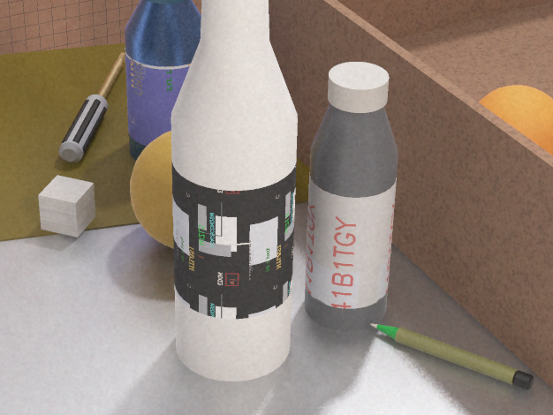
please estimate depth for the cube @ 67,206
32 inches
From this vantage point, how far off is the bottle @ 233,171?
25.6 inches
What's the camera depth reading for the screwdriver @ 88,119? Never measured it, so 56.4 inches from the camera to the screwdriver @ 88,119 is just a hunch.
35.7 inches
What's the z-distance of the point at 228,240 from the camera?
26.5 inches
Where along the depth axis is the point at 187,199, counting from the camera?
26.4 inches
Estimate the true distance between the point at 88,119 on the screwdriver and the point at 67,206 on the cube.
4.3 inches
